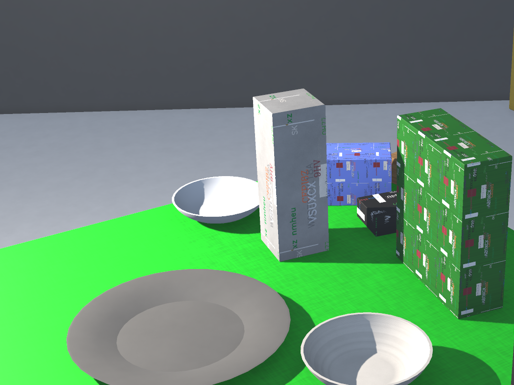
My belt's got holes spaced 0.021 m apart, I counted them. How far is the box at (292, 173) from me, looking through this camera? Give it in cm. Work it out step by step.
Physical size ≈ 9.4 cm
Edge pixels: (257, 177), (326, 173)
Size in pixels = √((326 − 257)² + (177 − 173)²) = 69 px
Focal length ≈ 980 px
Depth = focal length × physical size / size in pixels = 980 × 9.4 / 69 = 133.5 cm
